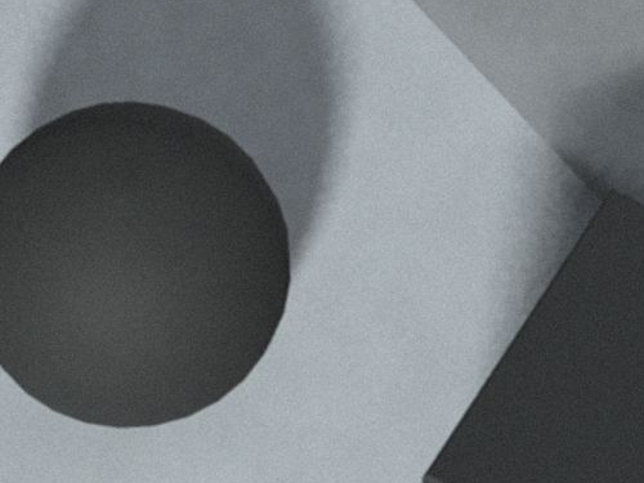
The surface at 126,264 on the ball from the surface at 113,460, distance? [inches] 1.5 inches
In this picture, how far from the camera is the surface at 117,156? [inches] 21.2 inches
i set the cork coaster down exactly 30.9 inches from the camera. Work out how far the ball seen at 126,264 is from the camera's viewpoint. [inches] 21 inches
